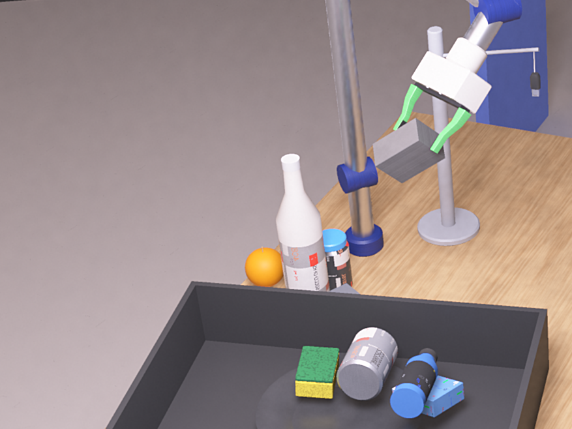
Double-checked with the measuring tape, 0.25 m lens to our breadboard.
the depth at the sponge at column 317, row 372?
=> 2.41 m.
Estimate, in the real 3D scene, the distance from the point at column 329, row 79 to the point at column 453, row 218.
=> 2.1 m.
